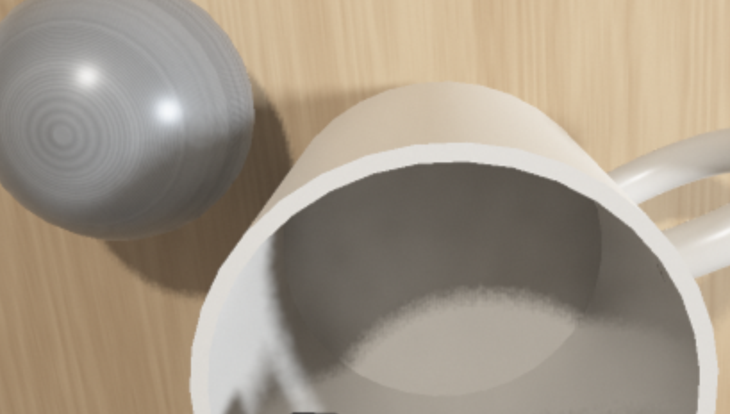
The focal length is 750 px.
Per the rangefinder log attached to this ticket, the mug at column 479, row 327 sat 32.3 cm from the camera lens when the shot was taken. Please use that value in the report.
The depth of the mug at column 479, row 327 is 32.3 cm.
